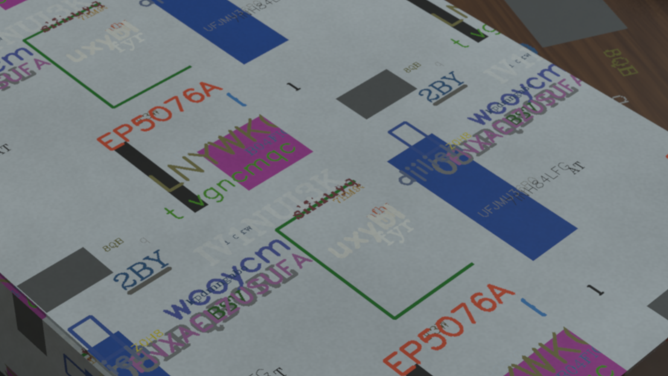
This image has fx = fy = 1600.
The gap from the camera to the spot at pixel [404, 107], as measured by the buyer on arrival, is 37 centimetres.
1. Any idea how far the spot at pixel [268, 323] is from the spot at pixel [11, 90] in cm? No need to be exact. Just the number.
10
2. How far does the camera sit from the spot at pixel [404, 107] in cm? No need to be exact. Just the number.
37
